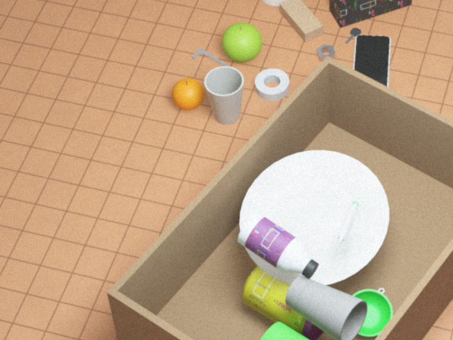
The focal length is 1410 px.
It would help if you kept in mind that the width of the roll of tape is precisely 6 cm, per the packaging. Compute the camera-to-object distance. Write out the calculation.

Actual size = 6.0 cm, as given
Edge pixels: (255, 84), (289, 84)
Apparent size = 289 - 255 = 34 px
Depth = focal length * actual size / apparent size = 1410 * 6.0 / 34 = 248.8 cm
